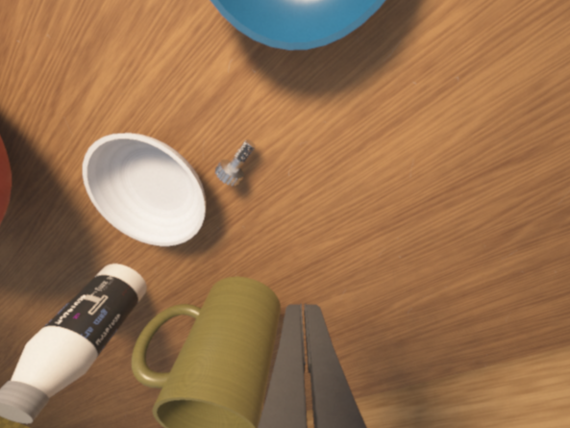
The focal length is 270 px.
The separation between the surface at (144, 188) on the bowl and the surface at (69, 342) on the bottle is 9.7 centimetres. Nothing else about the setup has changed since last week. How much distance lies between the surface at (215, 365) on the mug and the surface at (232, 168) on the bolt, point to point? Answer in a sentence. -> It comes to 10.2 centimetres.
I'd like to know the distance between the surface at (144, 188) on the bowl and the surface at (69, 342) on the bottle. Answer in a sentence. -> I get 9.7 centimetres.
